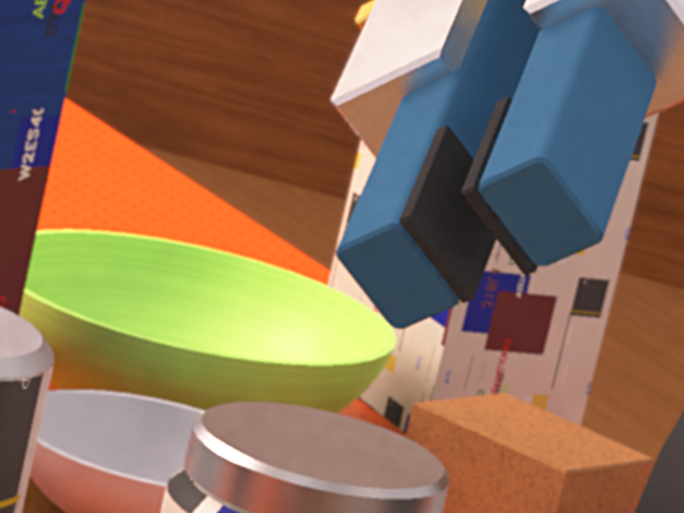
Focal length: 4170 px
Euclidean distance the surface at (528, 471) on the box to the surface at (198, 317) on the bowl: 0.18 meters.
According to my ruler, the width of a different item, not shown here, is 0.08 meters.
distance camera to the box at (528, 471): 1.39 meters.
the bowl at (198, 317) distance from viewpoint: 1.52 meters.
